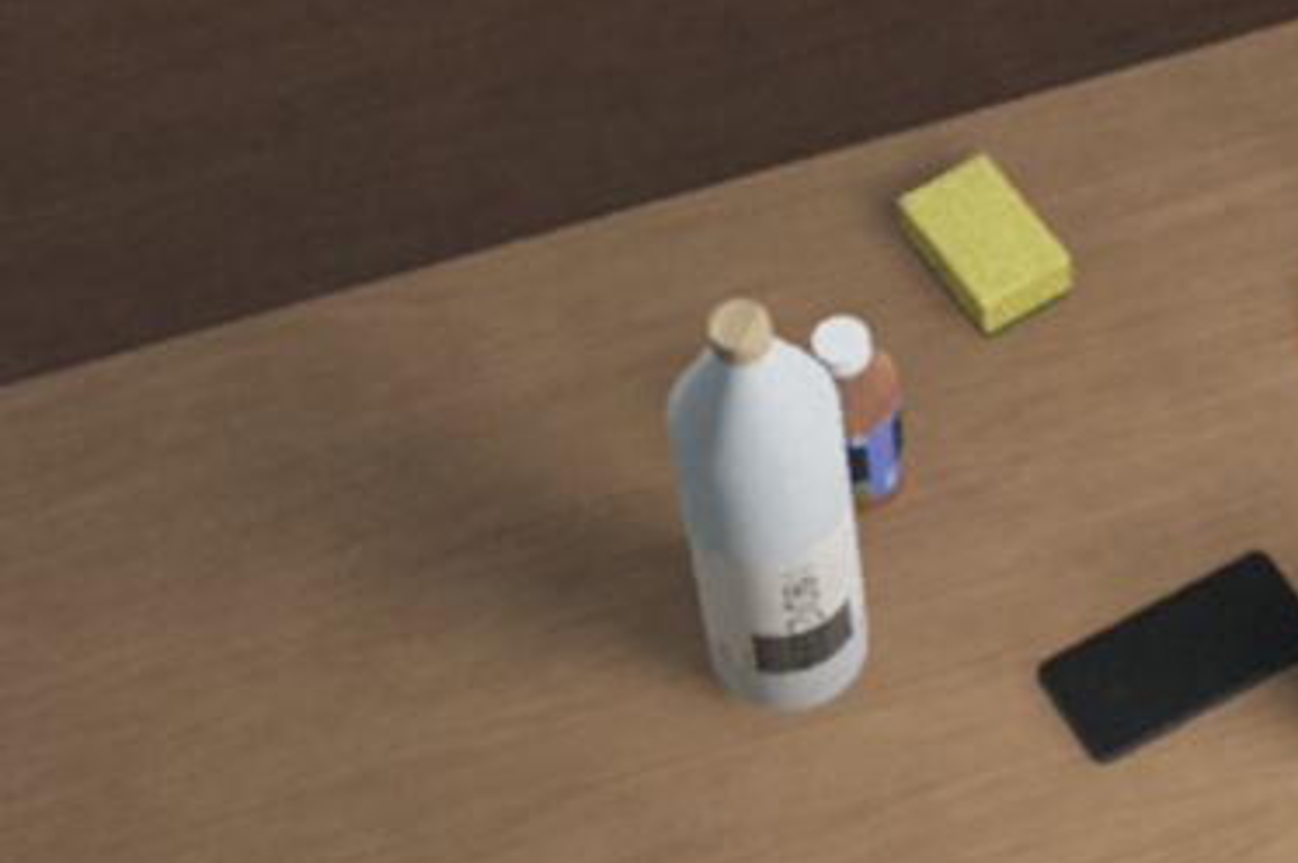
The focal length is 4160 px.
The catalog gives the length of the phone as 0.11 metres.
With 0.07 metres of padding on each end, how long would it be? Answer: 0.25 metres
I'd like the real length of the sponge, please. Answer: 0.07 metres
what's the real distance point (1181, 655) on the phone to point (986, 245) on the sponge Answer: 0.21 metres
